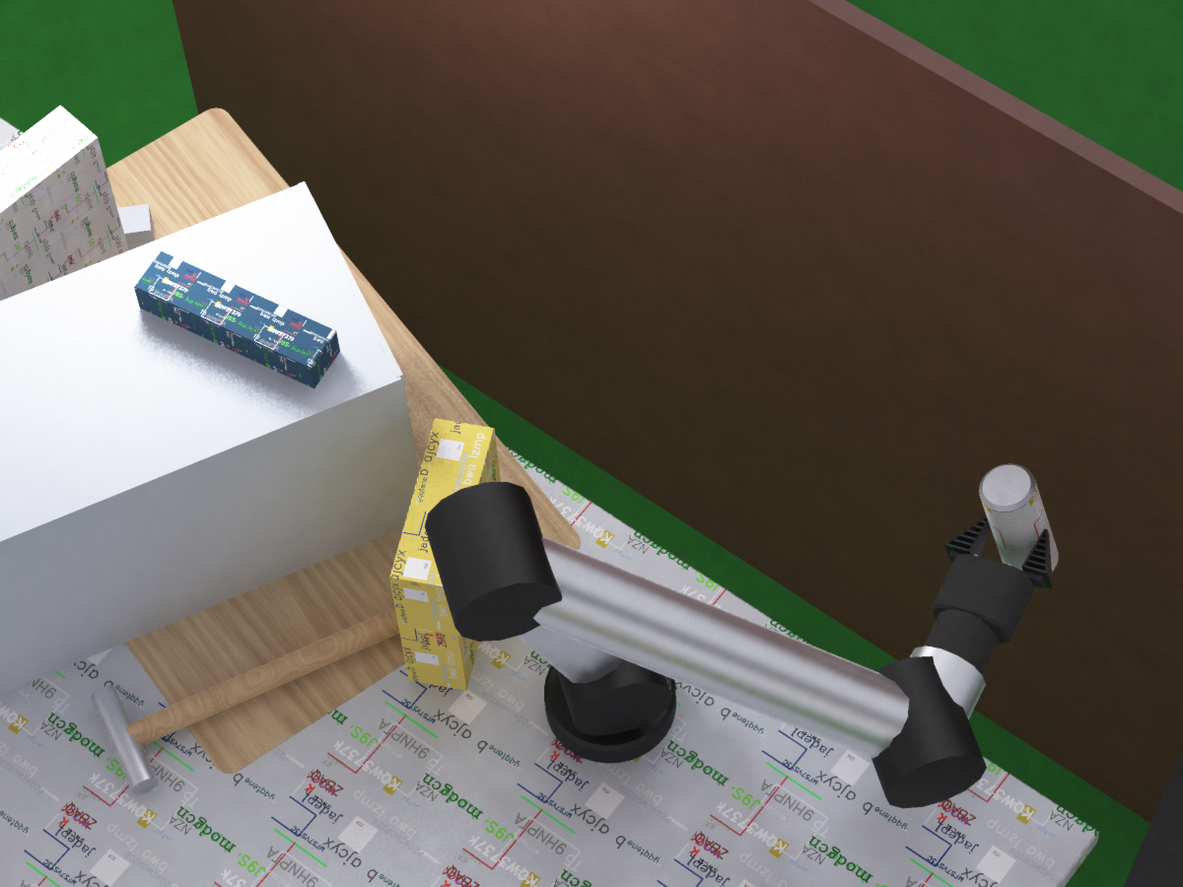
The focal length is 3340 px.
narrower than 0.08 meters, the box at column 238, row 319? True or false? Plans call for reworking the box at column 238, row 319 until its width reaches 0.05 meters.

True.

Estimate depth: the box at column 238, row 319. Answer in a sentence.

The box at column 238, row 319 is at a depth of 3.1 meters.

